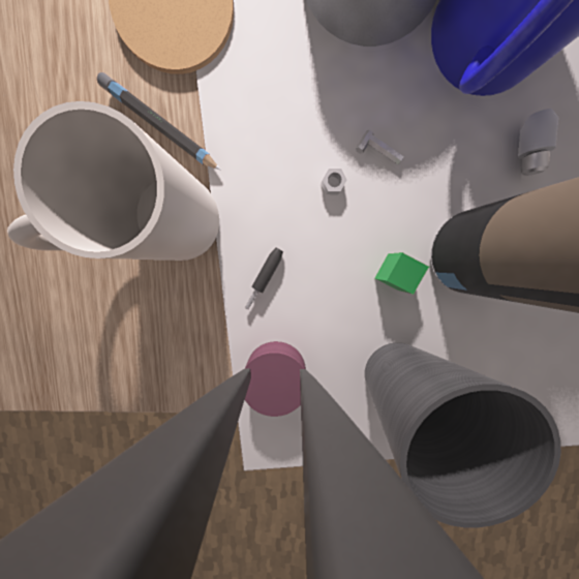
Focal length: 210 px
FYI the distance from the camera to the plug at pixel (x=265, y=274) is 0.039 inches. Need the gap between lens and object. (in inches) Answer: That 0.039 inches doesn't fit this picture. I'd estimate 6.5 inches.
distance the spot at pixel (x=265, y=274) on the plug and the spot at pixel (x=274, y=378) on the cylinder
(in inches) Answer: 3.1 inches
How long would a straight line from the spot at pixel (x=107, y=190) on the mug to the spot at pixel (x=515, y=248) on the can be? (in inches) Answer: 9.2 inches
